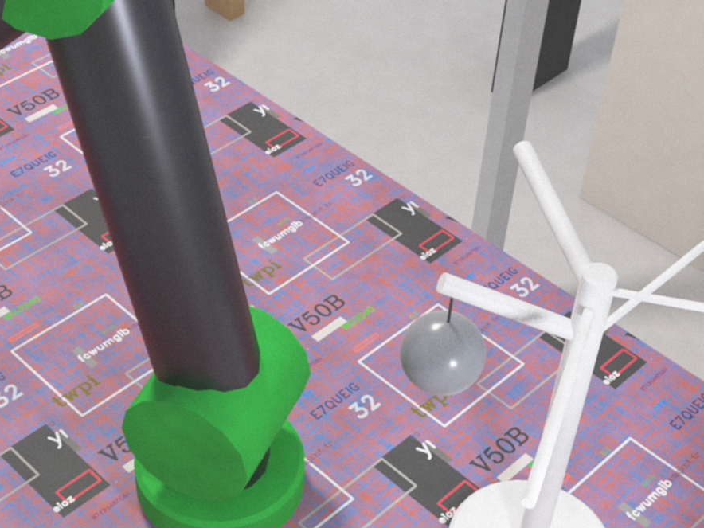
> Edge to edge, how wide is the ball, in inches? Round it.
The ball measures 2 inches across.
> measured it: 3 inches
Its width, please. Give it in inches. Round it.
Edge to edge, the ball spans 3 inches.
